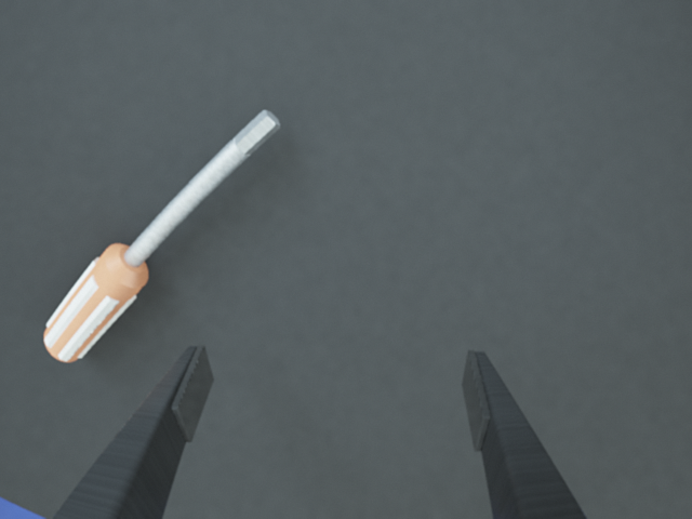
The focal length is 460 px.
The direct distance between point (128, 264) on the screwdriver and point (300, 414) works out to 0.083m.
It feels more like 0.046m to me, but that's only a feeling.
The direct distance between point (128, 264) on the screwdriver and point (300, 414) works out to 0.083m.
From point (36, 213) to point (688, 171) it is 0.198m.
